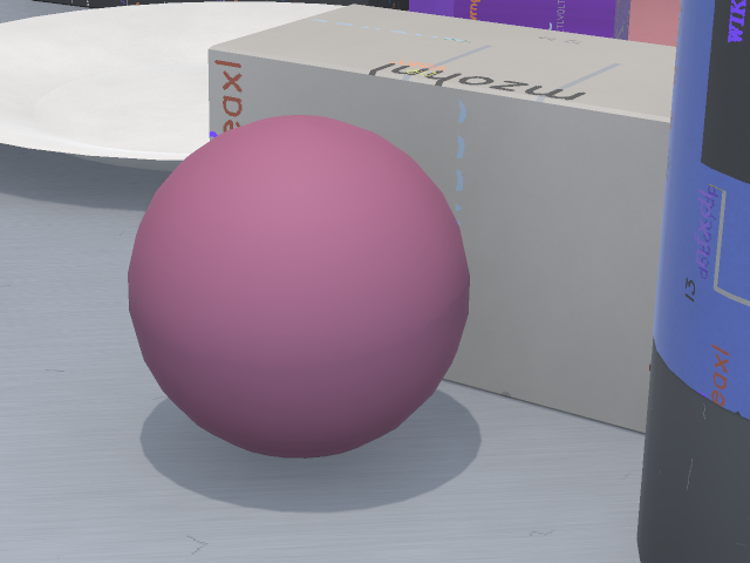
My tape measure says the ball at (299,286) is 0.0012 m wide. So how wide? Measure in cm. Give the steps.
0.0012 m can't be right, so I'll go by the picture.
Depth: about 32.1 cm
Endpoints: (147, 210), (452, 363)
Span in the image = sqrt((452 - 147)^2 + (363 - 210)^2) = 341 px
Focal length: about 1700 px
Actual span = depth * span in the image / focal length = 32.1 * 341 / 1700 = 6.4 cm
